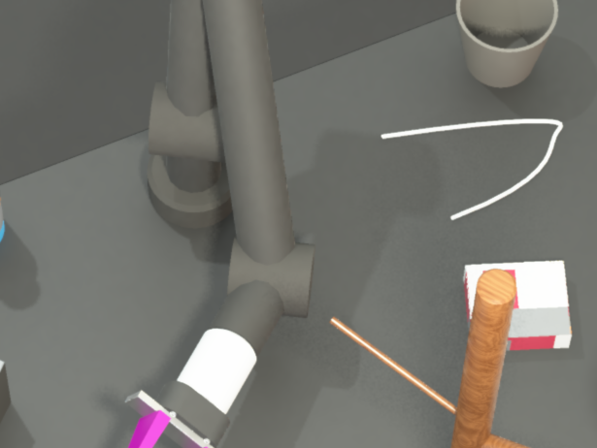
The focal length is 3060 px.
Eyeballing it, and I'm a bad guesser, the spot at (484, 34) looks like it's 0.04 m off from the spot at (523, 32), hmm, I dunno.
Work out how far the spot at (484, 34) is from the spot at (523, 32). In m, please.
About 0.03 m.

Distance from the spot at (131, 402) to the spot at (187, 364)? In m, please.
About 0.06 m.

